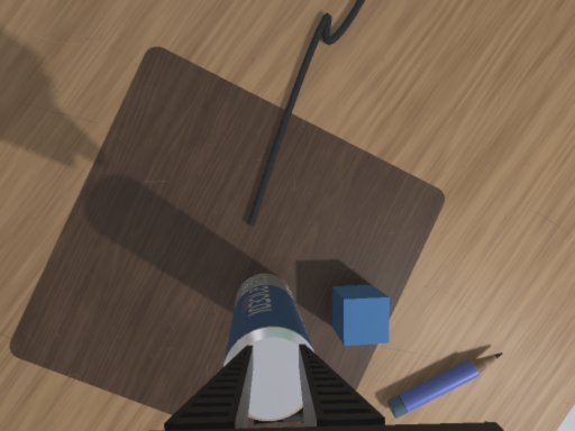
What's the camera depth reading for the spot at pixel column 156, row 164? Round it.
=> Looks like 29 cm.
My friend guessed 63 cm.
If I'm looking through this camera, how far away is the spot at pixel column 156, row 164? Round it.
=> Around 29 cm.
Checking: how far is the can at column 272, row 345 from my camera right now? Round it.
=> I'd say 17 cm.
